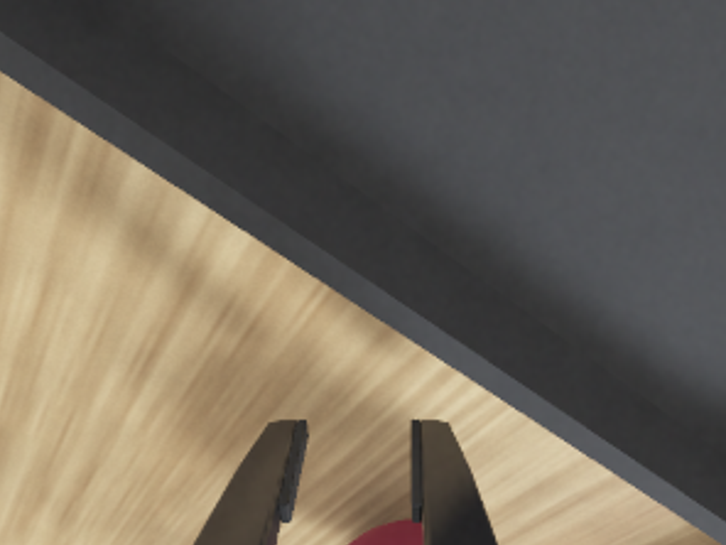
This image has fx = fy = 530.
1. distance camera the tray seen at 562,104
approximately 3 inches
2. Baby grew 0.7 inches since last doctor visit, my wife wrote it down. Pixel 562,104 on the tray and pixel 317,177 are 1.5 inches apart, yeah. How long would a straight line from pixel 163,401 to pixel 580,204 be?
approximately 4.2 inches
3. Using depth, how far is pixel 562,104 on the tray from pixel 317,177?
1.5 inches
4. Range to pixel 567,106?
approximately 2.9 inches
